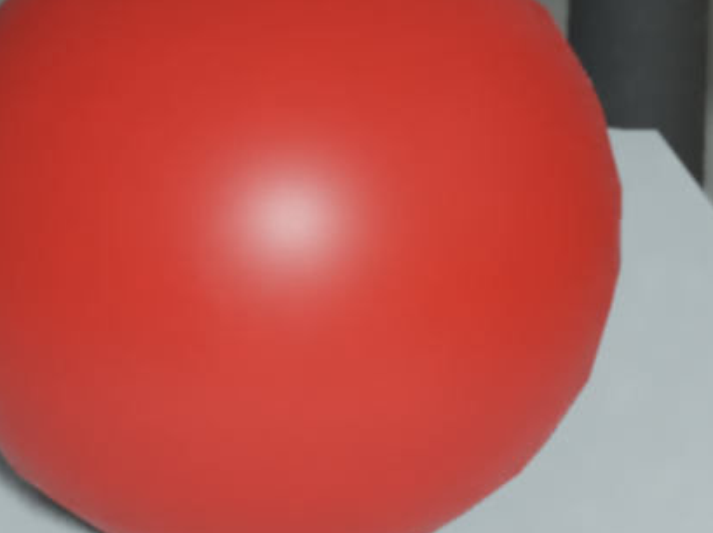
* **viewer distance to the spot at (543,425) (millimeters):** 378
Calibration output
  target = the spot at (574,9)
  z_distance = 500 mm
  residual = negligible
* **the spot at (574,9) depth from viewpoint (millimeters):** 500
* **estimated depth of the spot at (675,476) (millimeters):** 412
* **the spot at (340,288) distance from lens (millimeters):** 356
